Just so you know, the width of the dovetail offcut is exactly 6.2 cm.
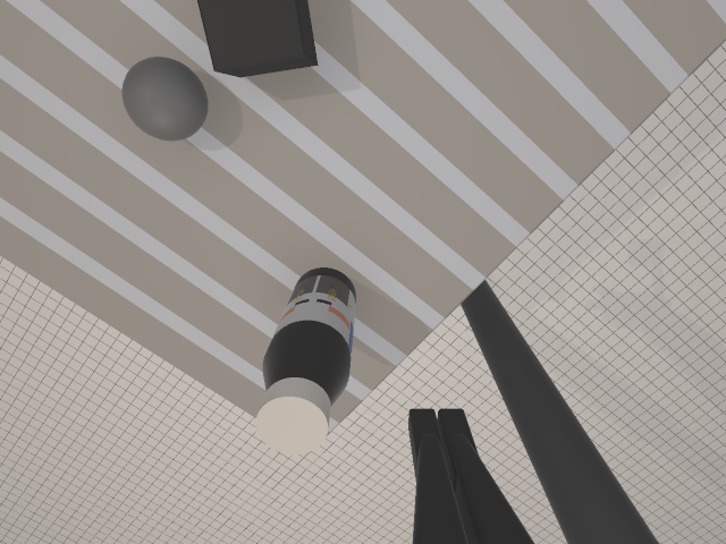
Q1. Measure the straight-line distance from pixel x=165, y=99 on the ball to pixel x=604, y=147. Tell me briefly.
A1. About 25 cm apart.

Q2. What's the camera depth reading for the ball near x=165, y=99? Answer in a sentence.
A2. Its depth is about 21.5 cm.

